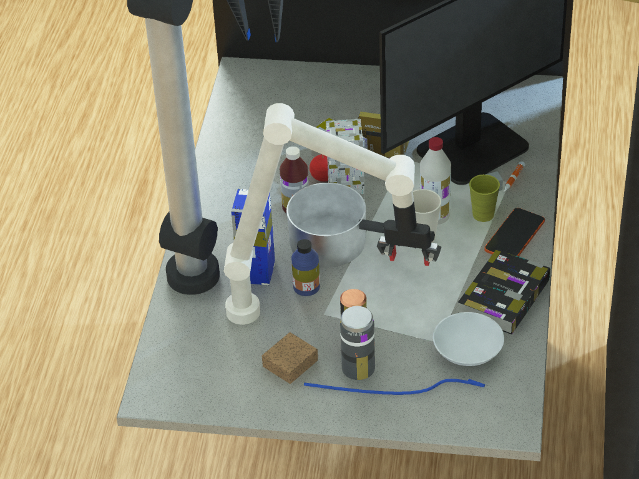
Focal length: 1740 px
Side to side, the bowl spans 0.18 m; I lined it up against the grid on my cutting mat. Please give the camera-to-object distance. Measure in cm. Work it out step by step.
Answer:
True size ≈ 18.0 cm (as stated)
Edges: (433, 338), (503, 338)
Size in pixels = 503 - 433 = 70 px
Depth = focal length × true size / size in pixels = 1740 × 18.0 / 70 = 447.4 cm
